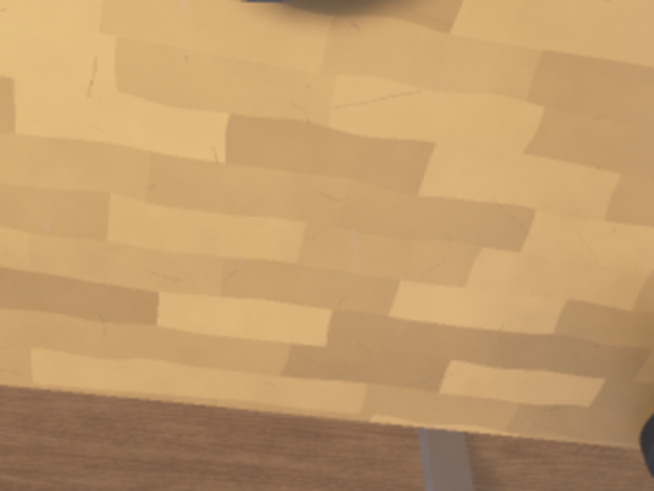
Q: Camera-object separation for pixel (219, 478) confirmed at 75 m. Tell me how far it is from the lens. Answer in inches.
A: 75 m can't be right. It looks like about 75 inches.
